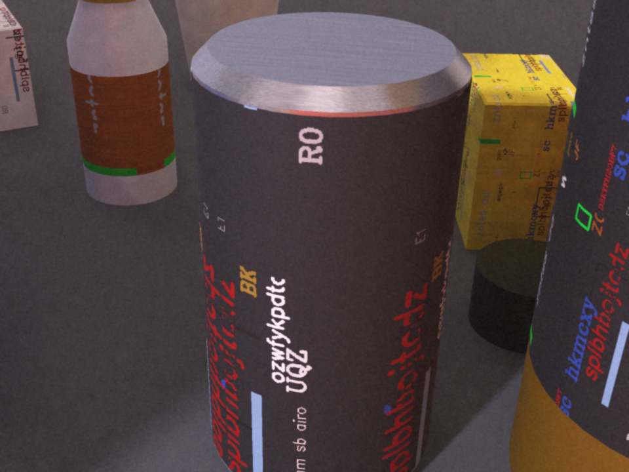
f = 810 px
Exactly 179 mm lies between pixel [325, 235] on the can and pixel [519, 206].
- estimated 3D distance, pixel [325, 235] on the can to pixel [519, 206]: 179 mm
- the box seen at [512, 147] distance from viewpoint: 322 mm
